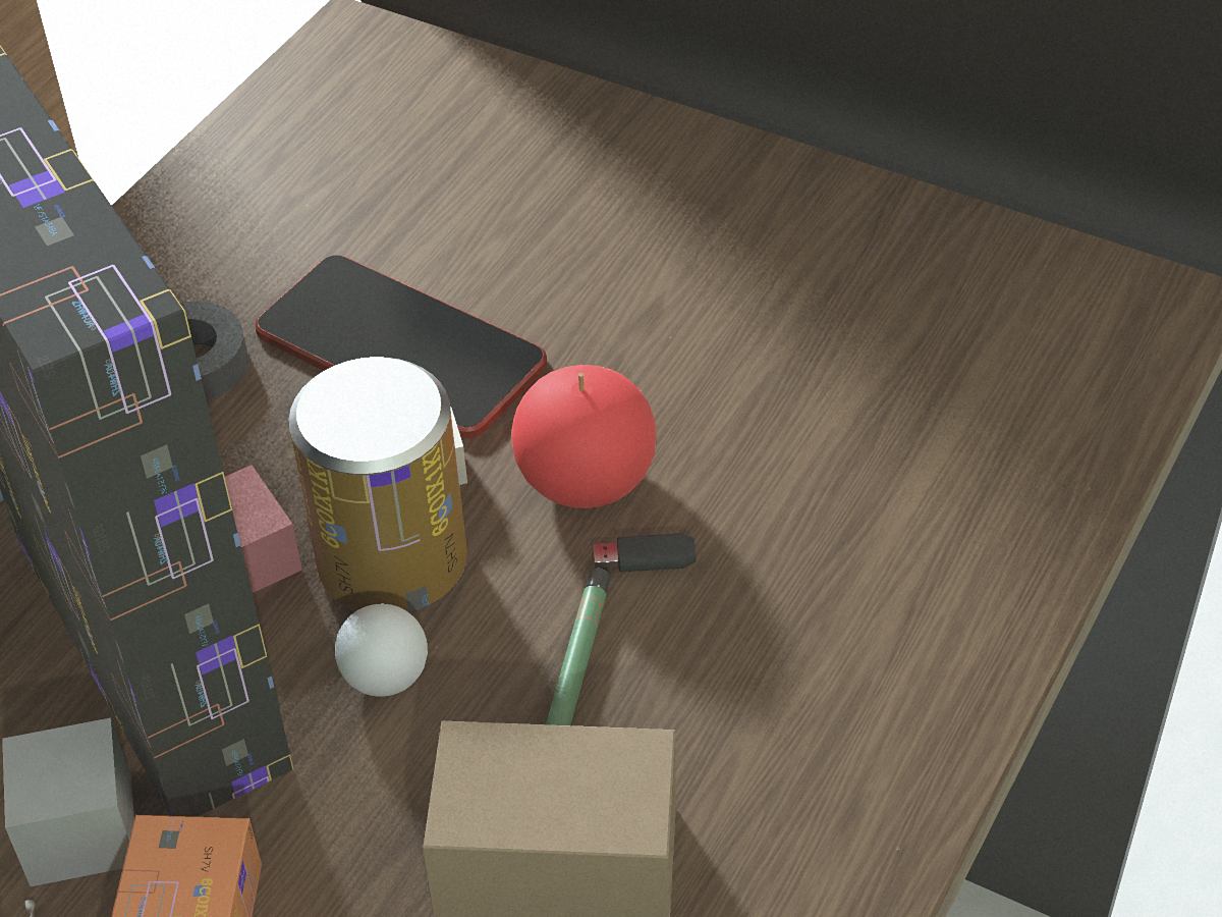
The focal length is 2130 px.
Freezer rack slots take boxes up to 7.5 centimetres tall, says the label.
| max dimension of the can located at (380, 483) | 12 centimetres |
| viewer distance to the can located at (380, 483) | 96 centimetres |
